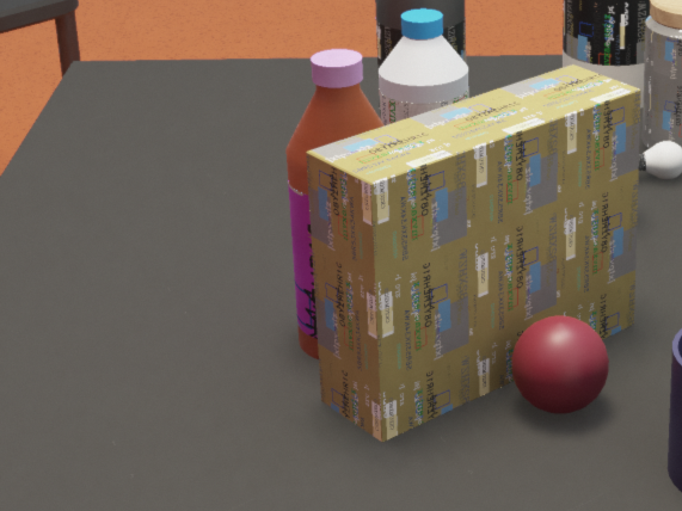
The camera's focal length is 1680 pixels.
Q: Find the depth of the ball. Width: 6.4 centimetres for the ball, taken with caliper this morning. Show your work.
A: Actual span ≈ 6.4 cm (as stated)
Endpoints: (525, 330), (594, 399)
Span in the image = √((594 - 525)² + (399 - 330)²) = 98 px
Depth = focal length × actual span / span in the image = 1680 × 6.4 / 98 = 109.7 cm
